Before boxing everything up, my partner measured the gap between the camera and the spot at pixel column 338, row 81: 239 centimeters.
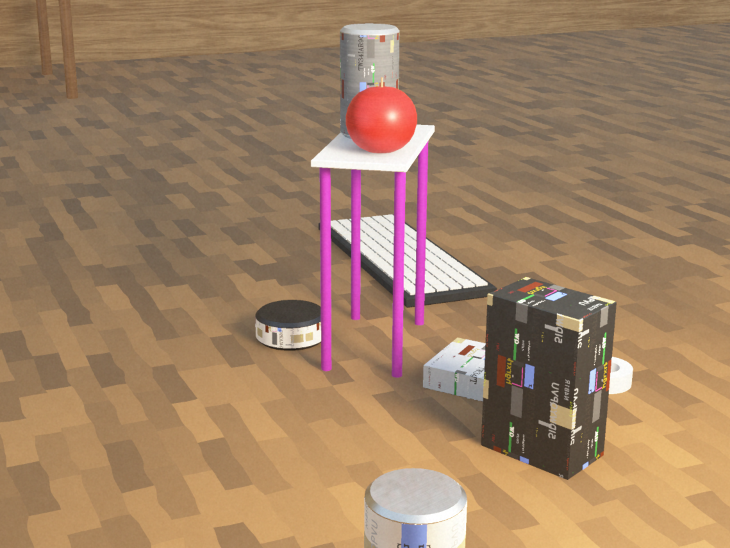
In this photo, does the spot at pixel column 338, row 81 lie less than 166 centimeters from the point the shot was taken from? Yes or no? No
